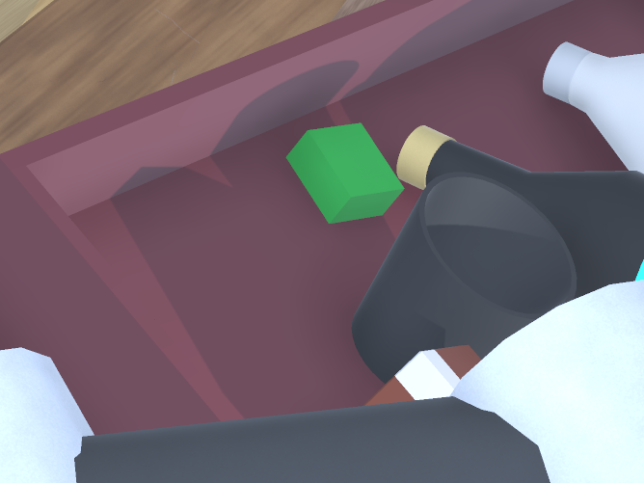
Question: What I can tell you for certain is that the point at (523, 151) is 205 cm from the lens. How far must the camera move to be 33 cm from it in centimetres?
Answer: 172

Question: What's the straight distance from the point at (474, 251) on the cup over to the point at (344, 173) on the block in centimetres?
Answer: 8

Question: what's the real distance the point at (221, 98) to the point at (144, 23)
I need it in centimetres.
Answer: 12

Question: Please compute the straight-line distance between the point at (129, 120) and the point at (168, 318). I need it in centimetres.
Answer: 10

